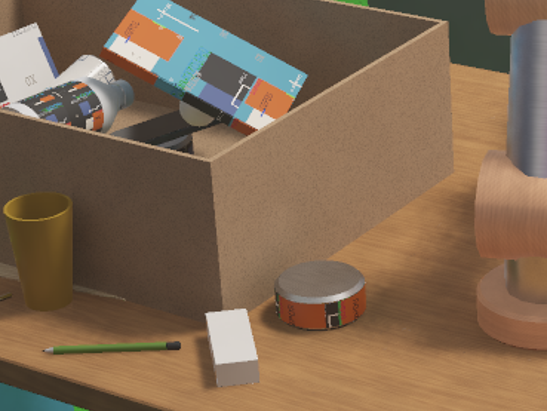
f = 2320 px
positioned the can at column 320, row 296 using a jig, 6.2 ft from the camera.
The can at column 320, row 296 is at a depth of 6.2 ft.
